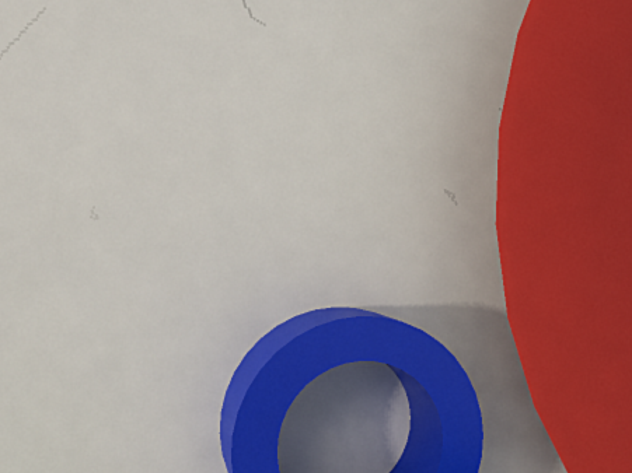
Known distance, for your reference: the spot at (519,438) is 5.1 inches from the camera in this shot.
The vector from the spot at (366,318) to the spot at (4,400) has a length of 2 inches.
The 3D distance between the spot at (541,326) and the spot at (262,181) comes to 1.8 inches.
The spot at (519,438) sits 5.1 inches from the camera.
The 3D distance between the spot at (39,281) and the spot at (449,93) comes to 2.6 inches.
